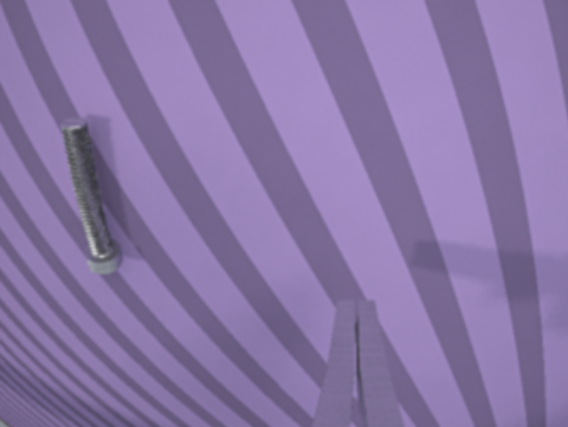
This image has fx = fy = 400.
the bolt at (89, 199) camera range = 13 cm
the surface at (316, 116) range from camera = 11 cm
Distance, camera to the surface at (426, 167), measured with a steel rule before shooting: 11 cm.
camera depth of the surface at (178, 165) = 13 cm
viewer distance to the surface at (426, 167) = 11 cm
